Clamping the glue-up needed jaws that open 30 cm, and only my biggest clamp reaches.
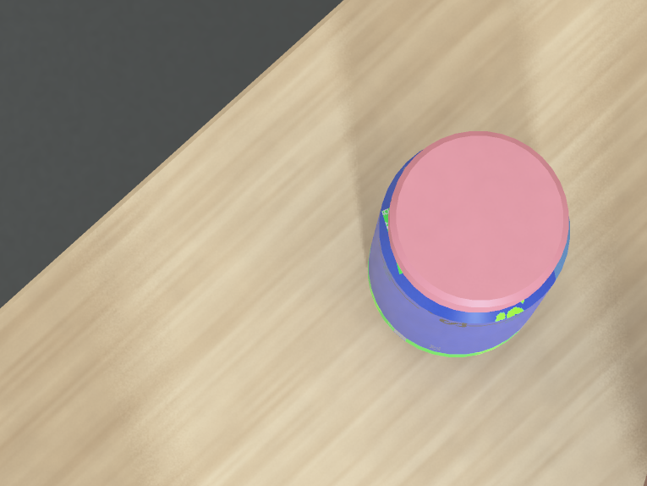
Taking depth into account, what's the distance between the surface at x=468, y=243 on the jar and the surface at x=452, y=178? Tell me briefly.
Approximately 2.2 cm.
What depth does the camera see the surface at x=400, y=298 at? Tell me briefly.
That's 90.6 cm.
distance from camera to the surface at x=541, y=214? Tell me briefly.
Estimated at 87.6 cm.
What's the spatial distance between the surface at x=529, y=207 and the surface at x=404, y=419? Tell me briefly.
Approximately 12.6 cm.
